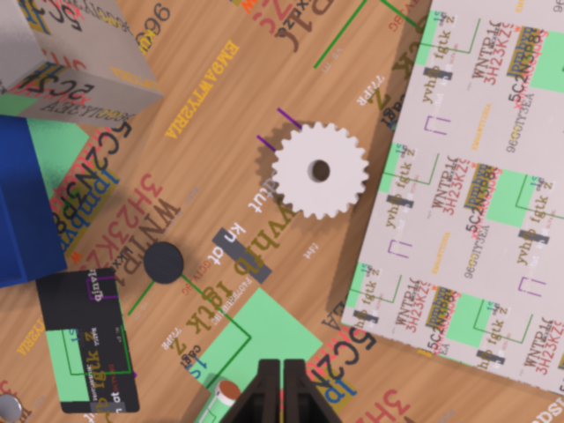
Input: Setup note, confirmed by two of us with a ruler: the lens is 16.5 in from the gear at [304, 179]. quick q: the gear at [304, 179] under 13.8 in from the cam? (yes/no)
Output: no
